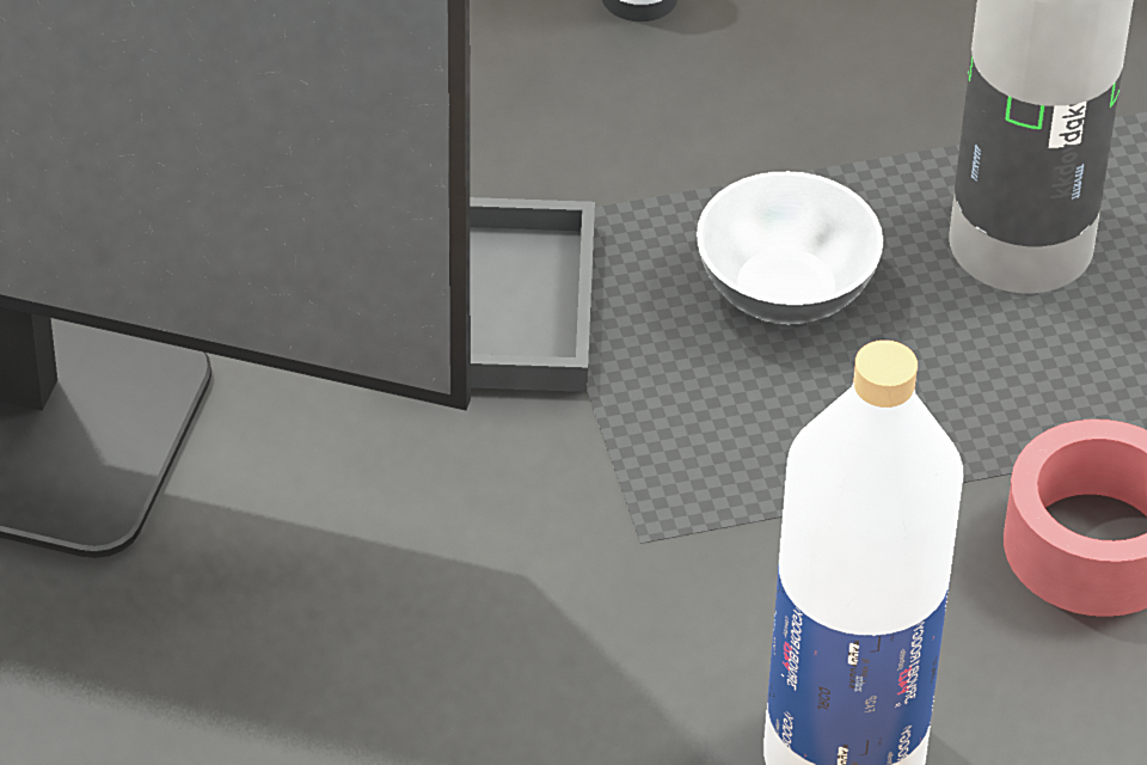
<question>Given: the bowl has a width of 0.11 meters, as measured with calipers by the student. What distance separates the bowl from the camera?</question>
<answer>2.54 meters from the camera.</answer>
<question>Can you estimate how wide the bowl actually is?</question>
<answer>The answer is 0.11 meters.</answer>
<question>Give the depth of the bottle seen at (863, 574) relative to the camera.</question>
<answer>2.1 meters from the camera.</answer>
